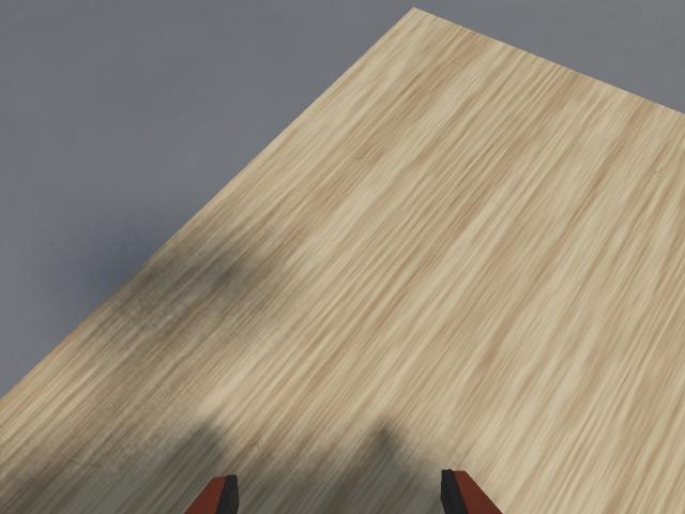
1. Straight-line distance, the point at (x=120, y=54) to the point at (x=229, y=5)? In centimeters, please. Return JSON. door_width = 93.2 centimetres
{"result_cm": 5.8}
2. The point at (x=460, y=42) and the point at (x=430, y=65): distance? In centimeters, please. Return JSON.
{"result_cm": 2}
